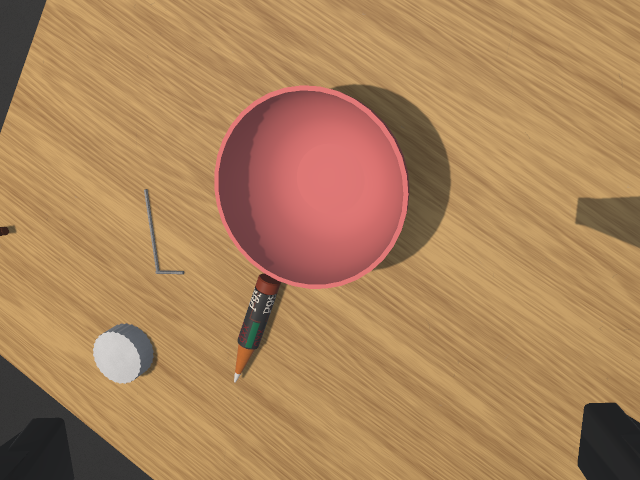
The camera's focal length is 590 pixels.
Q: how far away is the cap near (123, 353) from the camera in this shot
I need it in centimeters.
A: 50.5 cm
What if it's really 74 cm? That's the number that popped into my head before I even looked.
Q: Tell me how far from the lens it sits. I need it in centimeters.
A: 50.5 cm
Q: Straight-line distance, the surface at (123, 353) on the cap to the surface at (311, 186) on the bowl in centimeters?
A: 22.6 cm
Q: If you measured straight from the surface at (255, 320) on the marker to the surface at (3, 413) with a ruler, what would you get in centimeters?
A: 145 cm
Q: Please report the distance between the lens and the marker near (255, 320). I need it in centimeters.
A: 45.6 cm
